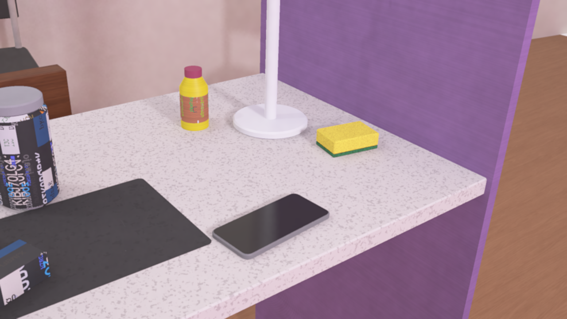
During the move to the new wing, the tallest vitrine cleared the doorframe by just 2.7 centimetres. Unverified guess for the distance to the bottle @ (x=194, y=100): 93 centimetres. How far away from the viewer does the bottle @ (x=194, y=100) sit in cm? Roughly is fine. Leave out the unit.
104

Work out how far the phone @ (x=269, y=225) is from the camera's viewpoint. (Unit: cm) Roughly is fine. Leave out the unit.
79

